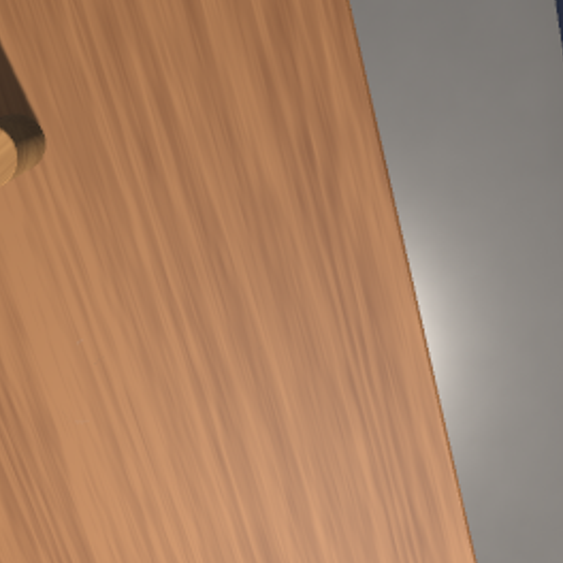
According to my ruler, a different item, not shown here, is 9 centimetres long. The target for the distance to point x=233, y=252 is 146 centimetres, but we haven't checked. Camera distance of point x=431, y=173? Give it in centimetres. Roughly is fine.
Around 108 centimetres.
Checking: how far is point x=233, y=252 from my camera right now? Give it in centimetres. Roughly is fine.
Around 44 centimetres.
